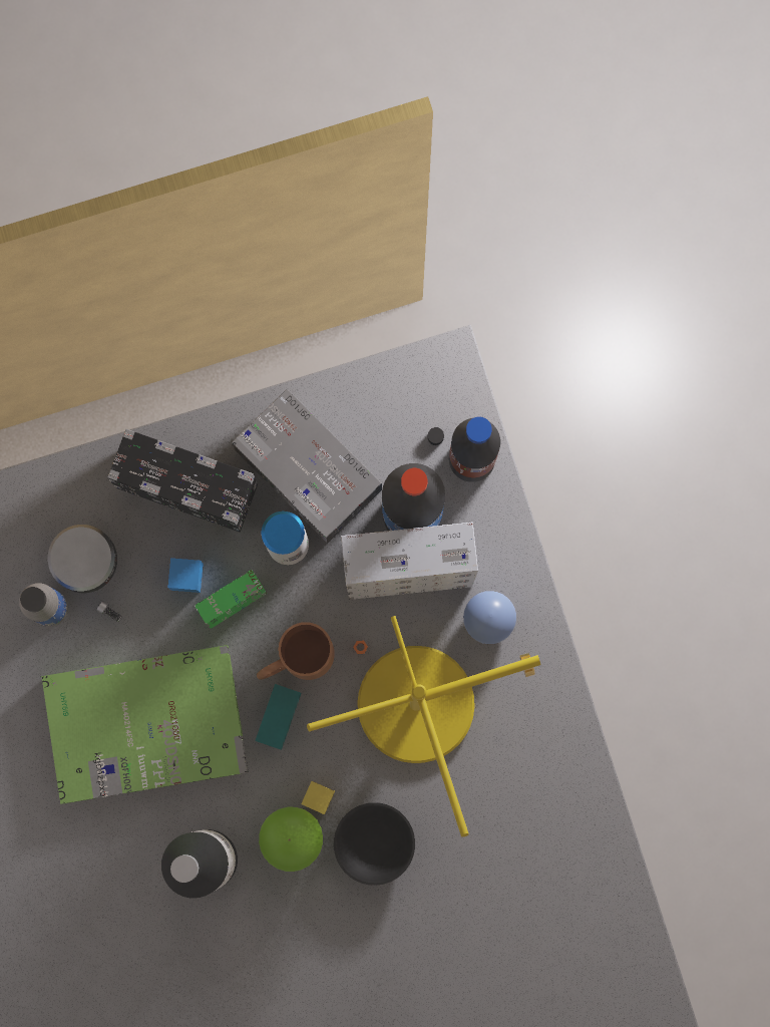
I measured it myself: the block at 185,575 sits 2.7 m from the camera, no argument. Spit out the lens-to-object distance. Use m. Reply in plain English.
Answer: The camera sees the block at 185,575 at a depth of 2.7 m.
